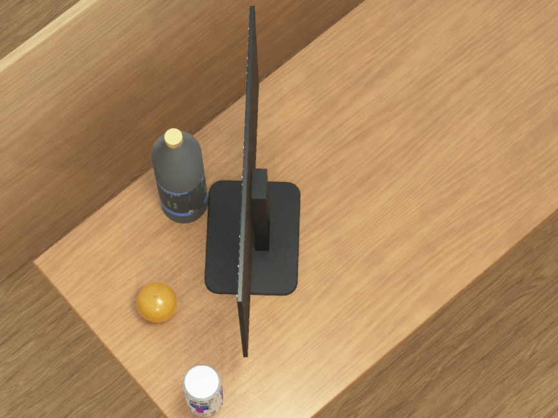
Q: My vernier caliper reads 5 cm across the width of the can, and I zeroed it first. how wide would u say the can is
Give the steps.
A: Actual size ≈ 5.0 cm, as given
There's nothing to calculate: the width is 5.0 cm.
